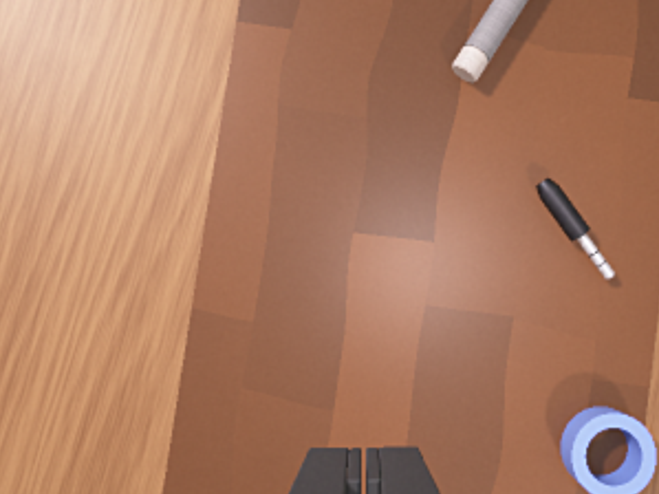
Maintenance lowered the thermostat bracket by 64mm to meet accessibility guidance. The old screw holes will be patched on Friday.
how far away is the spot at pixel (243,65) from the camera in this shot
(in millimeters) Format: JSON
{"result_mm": 380}
